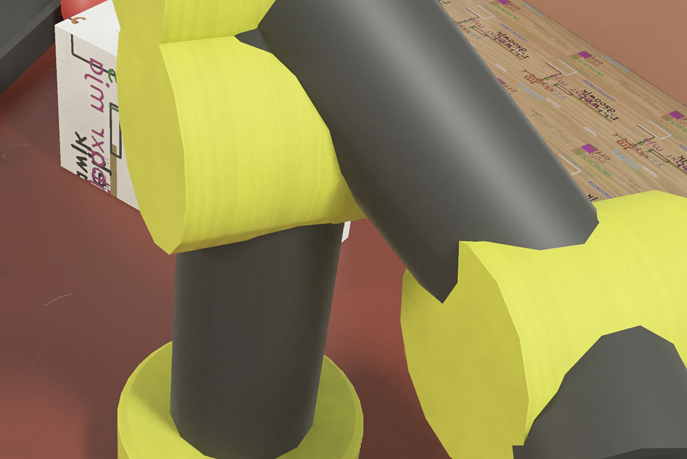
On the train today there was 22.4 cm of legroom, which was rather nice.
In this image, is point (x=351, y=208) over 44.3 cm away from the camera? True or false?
False.
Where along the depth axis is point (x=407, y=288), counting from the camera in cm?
About 39 cm.
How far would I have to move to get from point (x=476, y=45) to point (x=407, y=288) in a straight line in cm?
About 206.6 cm.
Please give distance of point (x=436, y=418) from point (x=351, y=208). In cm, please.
About 7.9 cm.
